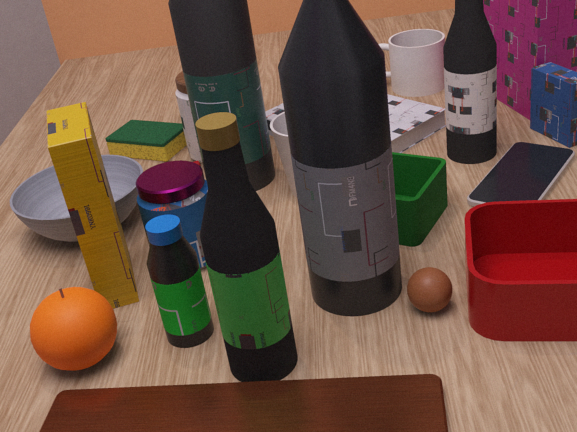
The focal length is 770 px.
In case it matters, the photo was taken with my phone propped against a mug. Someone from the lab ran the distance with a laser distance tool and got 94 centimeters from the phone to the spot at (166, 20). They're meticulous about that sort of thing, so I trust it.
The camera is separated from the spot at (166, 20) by 94 centimeters.
